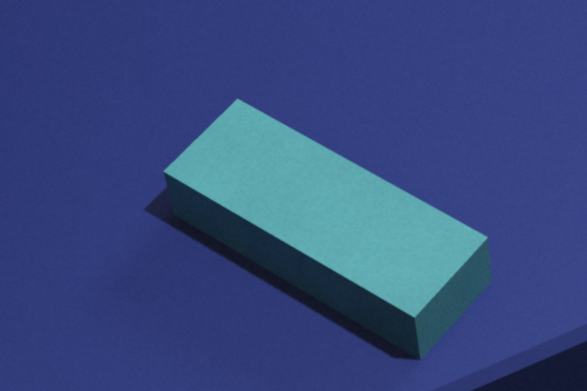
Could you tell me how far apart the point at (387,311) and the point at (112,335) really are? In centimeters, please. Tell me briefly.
roughly 5.2 centimeters
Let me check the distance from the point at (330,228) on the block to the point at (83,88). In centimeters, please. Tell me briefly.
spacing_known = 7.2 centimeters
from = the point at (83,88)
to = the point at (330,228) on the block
7.2 centimeters
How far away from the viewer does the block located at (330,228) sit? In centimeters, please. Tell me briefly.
That's 47 centimeters.
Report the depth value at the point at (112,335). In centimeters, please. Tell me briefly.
The camera is 47.6 centimeters from the point at (112,335).
